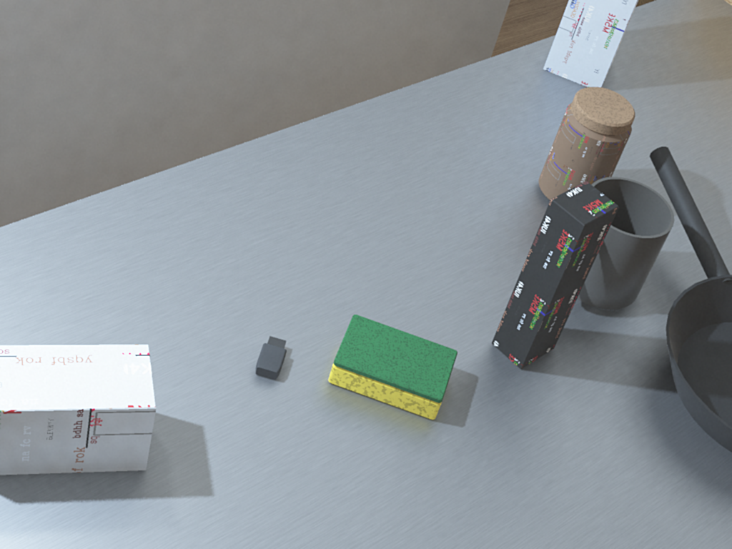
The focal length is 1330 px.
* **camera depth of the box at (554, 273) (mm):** 1155
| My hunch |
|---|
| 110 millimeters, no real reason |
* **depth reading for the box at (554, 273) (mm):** 1155
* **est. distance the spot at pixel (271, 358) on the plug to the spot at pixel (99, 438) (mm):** 193
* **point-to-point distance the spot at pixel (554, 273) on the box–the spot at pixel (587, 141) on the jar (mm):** 247
